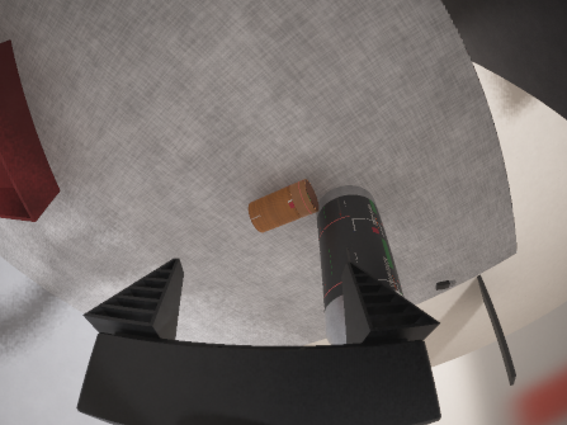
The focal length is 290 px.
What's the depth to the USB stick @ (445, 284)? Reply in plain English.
Its depth is about 0.389 m.
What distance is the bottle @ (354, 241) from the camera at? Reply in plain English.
Maybe 0.227 m.
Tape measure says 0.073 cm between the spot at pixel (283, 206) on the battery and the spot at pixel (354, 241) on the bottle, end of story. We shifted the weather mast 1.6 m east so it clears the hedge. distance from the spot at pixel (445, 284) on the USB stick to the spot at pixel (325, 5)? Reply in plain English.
Approximately 0.402 m.
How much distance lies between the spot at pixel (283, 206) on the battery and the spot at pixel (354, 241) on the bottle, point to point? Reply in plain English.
I think there's been a mix-up: it looks like 0.073 m, not 0.073 cm.
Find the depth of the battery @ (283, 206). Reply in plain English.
I'd say 0.262 m.
